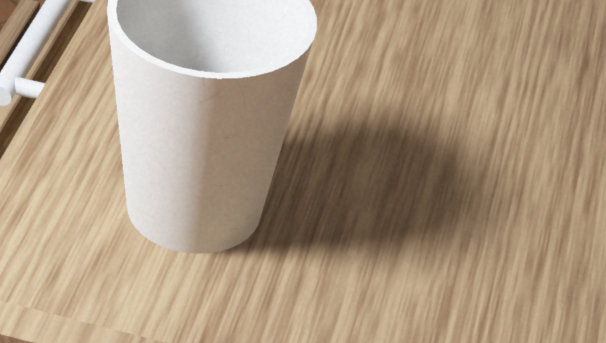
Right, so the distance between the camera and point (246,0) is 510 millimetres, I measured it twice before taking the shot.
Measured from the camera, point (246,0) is 510 millimetres away.
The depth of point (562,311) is 514 millimetres.
